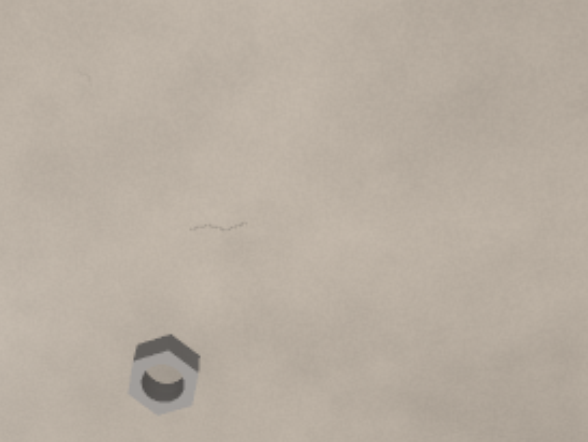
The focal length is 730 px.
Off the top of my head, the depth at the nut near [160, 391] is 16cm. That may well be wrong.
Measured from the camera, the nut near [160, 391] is 18cm away.
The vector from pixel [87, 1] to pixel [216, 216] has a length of 5.7cm.
